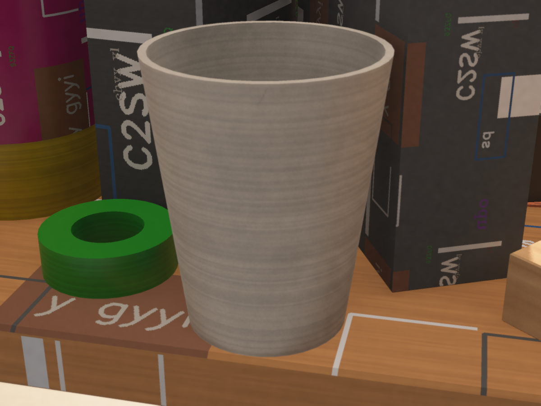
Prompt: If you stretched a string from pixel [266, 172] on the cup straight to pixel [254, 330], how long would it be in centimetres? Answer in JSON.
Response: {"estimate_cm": 6.6}

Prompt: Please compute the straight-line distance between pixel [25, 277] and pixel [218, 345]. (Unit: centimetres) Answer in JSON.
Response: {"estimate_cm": 10.3}

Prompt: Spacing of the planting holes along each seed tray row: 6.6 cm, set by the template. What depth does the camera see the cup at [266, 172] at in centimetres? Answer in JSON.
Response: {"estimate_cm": 27.8}

